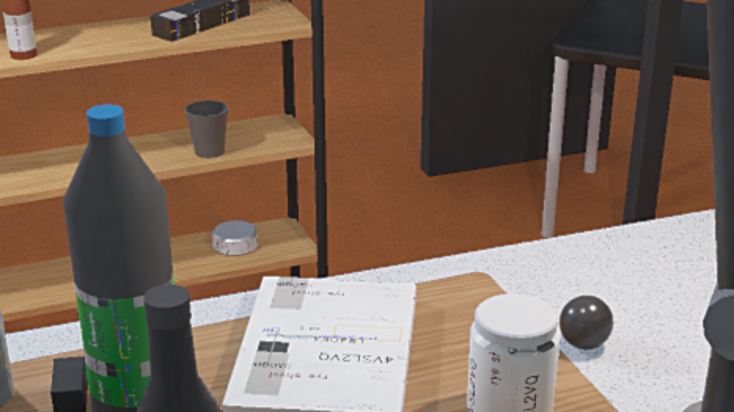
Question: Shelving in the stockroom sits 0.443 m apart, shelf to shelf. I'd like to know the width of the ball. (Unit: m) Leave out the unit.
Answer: 0.052

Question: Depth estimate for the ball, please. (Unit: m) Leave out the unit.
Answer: 1.31

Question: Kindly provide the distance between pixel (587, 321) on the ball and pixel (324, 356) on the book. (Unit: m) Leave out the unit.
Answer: 0.268

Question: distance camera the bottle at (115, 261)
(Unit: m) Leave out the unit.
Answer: 1.107

